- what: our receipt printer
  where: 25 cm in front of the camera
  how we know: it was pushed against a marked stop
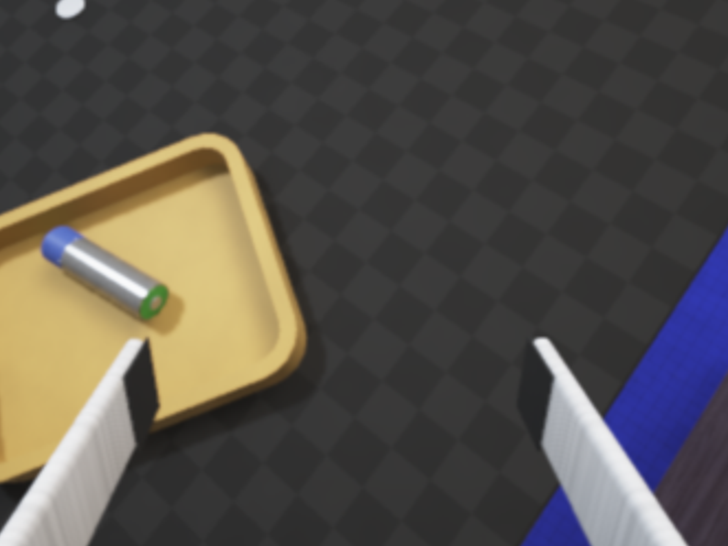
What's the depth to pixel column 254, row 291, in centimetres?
~27.3 cm.

